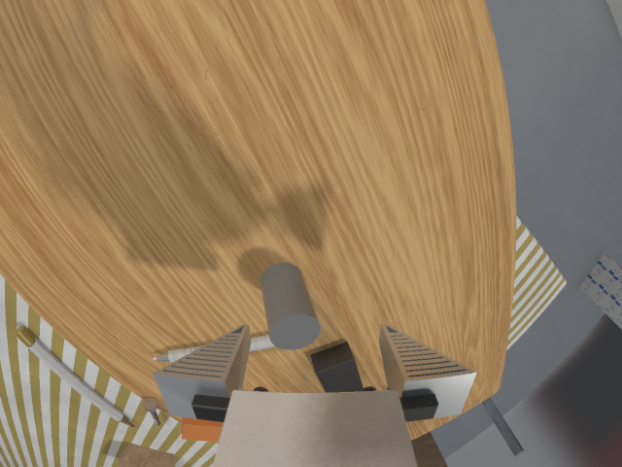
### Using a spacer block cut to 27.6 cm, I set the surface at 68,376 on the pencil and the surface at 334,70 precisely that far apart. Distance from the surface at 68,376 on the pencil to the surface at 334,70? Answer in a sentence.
No need to estimate: it's 27.6 cm.

